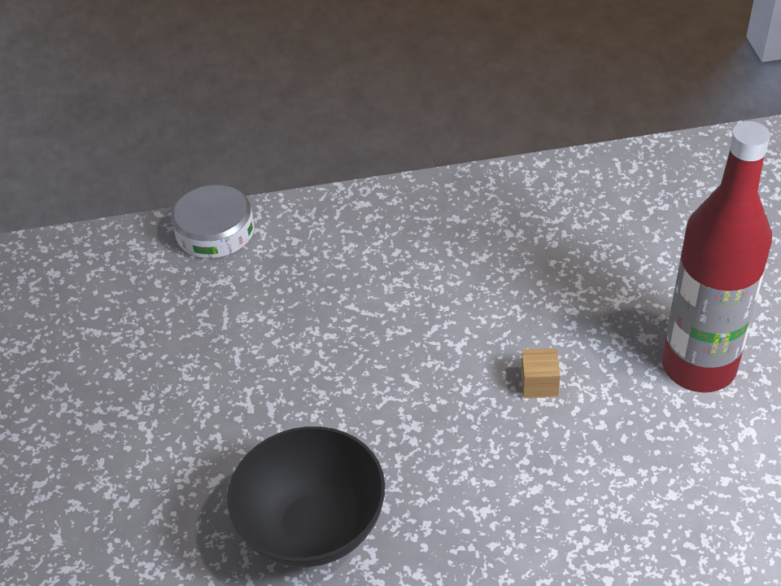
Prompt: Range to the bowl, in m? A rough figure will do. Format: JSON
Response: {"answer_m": 1.11}

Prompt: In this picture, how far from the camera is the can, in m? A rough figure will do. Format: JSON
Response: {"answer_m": 1.29}

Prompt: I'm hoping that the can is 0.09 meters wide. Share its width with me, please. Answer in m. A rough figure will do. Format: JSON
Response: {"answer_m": 0.08}

